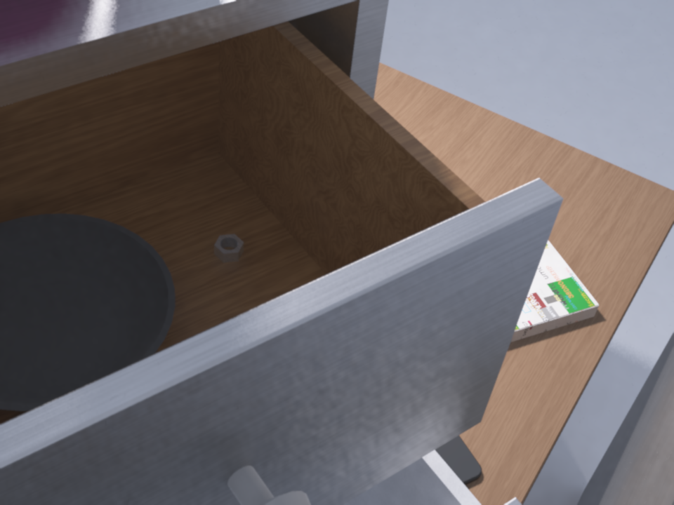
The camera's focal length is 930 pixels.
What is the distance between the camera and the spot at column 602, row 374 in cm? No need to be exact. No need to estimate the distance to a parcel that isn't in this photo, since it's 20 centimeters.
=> 203
